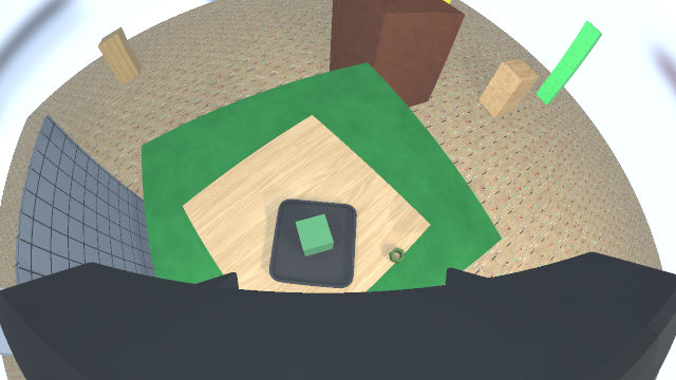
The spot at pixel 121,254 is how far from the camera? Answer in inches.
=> ~19 inches.
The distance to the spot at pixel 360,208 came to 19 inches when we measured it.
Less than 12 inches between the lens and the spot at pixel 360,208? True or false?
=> False.
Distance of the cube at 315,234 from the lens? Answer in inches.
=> ~16 inches.
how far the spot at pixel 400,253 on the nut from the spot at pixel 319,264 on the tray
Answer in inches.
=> ~6 inches.
